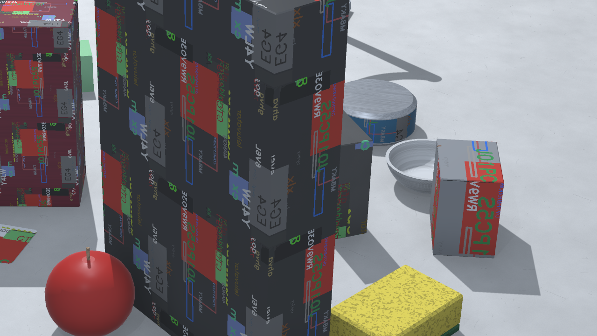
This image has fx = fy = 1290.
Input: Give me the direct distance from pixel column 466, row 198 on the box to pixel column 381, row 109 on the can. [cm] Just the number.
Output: 20.9
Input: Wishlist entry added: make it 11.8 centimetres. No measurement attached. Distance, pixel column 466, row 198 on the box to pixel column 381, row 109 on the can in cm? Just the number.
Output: 20.9
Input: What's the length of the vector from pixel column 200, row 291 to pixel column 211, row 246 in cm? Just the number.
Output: 4.6
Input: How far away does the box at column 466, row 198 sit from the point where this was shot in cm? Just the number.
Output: 105.3
